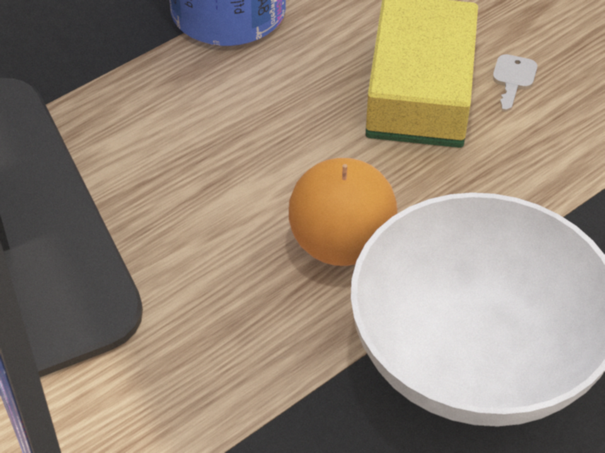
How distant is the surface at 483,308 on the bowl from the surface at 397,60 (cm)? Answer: About 16.8 cm.
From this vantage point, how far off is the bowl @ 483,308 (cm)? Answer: About 68.5 cm.
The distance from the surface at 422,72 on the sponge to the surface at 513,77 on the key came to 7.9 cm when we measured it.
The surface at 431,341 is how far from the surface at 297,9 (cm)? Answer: About 27.9 cm.
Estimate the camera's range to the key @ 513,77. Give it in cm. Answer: About 79.8 cm.
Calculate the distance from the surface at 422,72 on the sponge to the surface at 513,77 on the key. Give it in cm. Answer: 7.9 cm.
